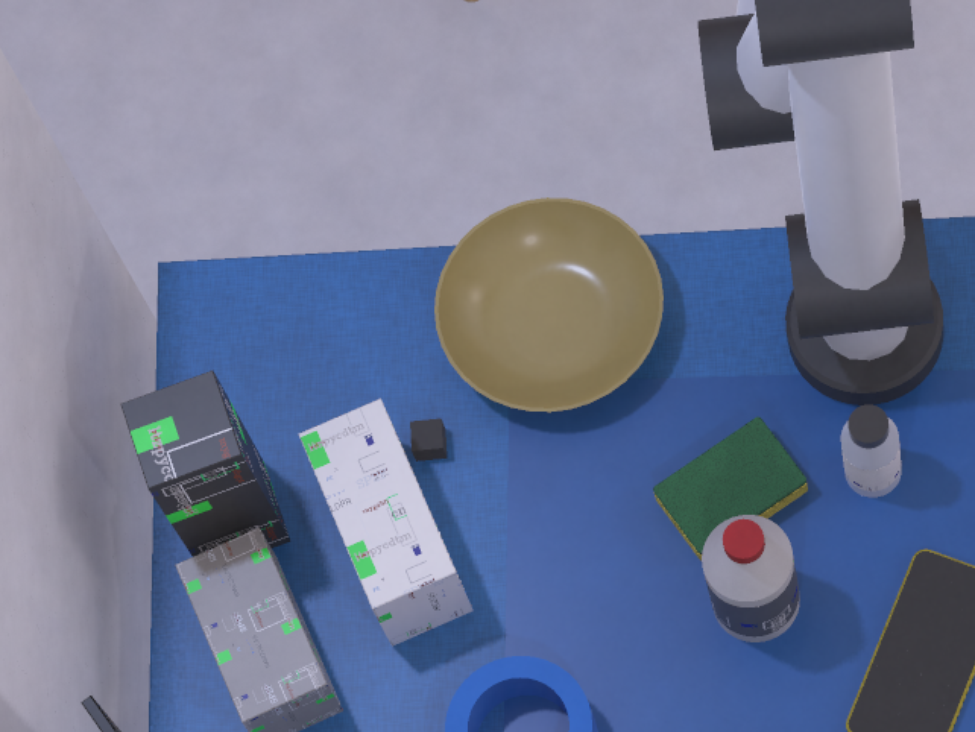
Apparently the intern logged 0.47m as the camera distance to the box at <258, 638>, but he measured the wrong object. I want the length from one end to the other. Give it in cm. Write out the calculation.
Depth ≈ 287.1 cm
Opposite edges: (218, 546), (298, 730)
Span in the image = √((298 − 218)² + (730 − 546)²) = 201 px
Focal length ≈ 3840 px
Real span = depth × span in the image / focal length = 287.1 × 201 / 3840 = 15.0 cm
